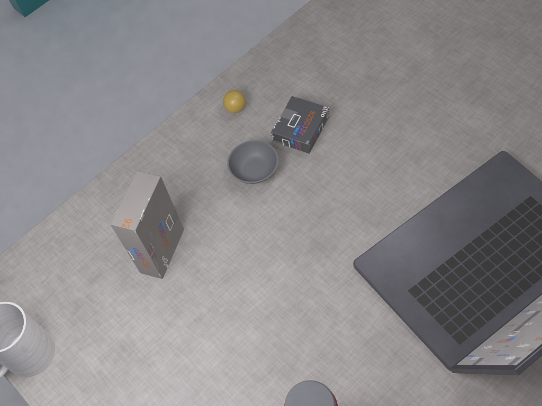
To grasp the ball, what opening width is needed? 41 mm or so.
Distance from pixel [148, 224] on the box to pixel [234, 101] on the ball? That's roughly 336 mm.
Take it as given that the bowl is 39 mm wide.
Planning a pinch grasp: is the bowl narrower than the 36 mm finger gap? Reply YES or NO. NO
